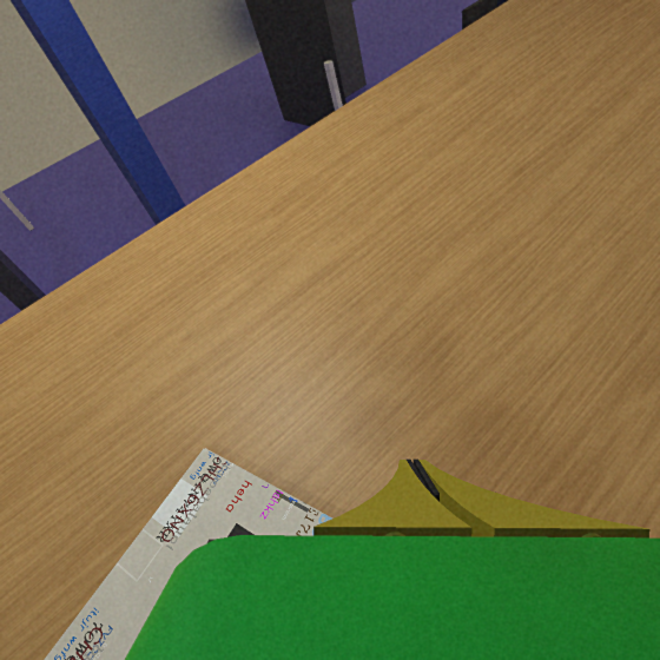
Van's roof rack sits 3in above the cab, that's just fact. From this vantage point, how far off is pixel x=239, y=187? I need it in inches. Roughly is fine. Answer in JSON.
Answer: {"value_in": 23}
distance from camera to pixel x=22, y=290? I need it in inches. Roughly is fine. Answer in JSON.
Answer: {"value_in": 65}
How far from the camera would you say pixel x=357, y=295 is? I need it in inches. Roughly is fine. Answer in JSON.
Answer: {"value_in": 15}
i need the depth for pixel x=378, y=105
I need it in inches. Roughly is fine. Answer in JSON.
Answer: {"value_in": 25}
